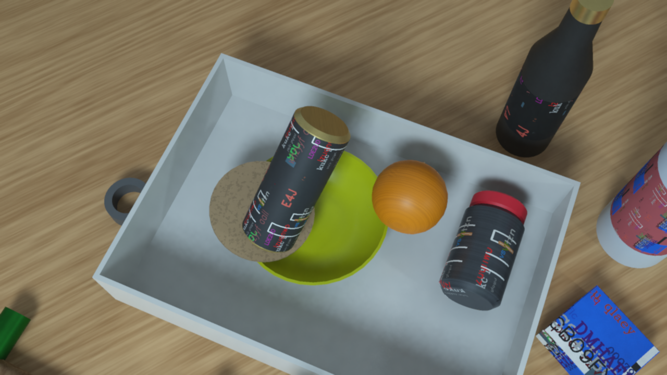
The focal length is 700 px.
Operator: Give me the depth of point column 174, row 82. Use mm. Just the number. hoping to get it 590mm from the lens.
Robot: 800
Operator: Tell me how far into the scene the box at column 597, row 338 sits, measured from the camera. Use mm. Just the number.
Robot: 654
